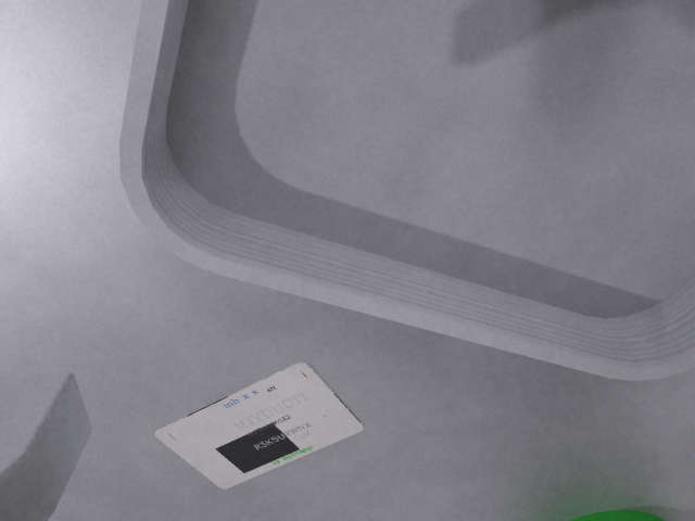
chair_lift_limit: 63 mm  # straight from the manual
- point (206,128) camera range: 182 mm.
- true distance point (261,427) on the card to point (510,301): 131 mm.
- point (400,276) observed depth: 206 mm.
